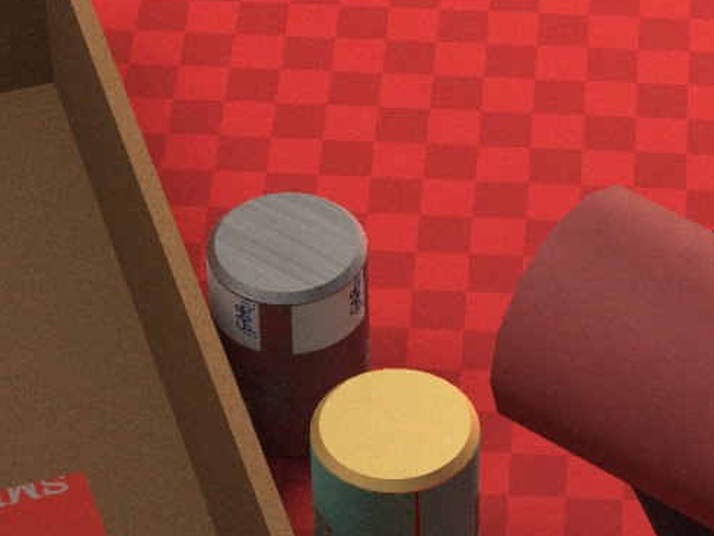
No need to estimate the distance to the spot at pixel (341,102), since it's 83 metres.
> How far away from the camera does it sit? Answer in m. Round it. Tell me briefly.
It looks closer to 1.9 metres, so I'd double-check that 83 metres.
